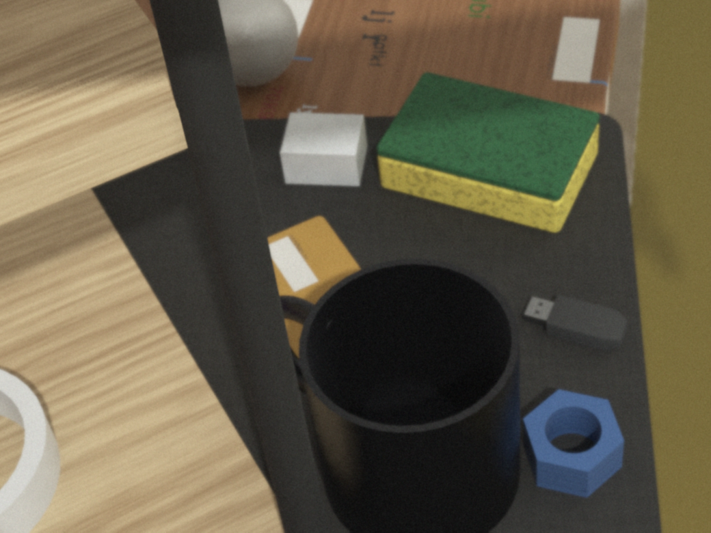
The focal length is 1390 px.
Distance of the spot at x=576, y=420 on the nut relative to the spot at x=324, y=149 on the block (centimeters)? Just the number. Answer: 20.4
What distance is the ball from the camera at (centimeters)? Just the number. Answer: 74.8
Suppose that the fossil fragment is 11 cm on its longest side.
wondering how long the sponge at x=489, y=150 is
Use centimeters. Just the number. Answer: 10.4
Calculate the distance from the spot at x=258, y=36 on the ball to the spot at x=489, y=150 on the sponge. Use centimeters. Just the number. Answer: 14.7
